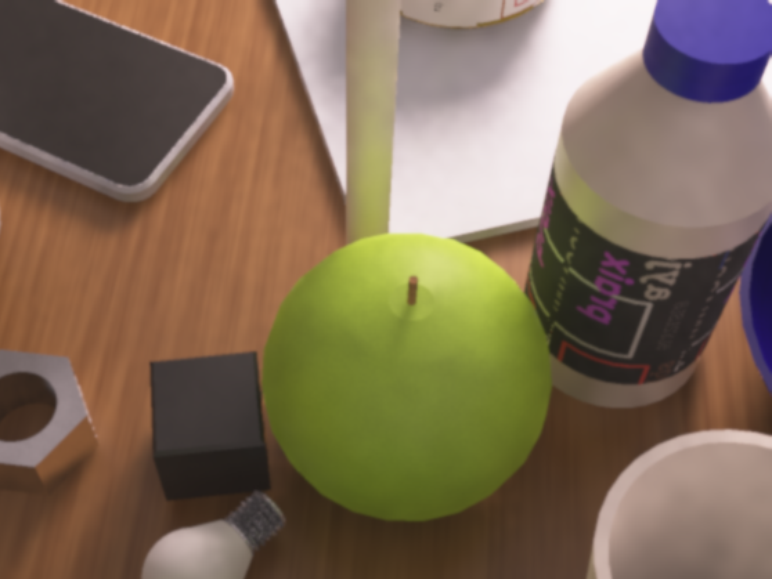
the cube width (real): 1.3 inches
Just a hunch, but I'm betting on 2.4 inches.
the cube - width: 1.3 inches
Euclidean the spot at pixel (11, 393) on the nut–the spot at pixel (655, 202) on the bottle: 8.1 inches
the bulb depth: 12.7 inches
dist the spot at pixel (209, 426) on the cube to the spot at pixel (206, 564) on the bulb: 1.6 inches
